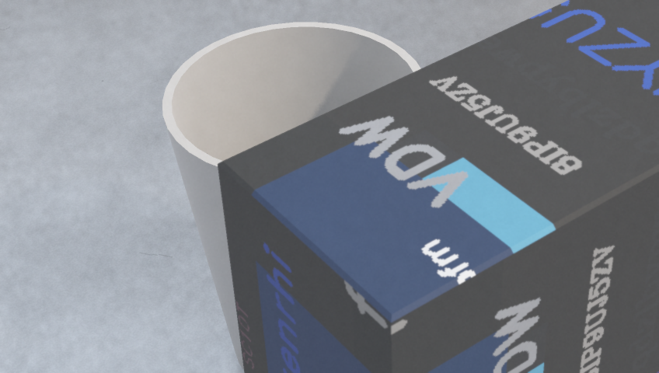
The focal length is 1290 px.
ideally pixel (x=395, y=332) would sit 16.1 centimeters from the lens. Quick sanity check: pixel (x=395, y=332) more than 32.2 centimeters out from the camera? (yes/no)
no

